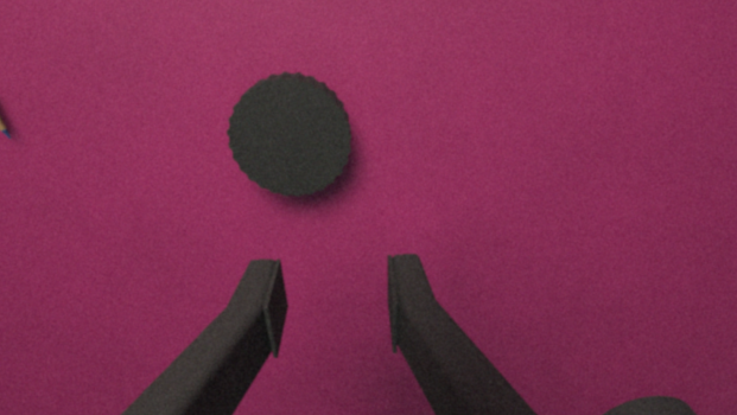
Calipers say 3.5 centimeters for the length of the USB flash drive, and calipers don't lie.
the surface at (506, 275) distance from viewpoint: 25.3 centimeters
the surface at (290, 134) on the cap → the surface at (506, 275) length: 16.1 centimeters
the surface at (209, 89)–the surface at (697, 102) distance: 24.6 centimeters
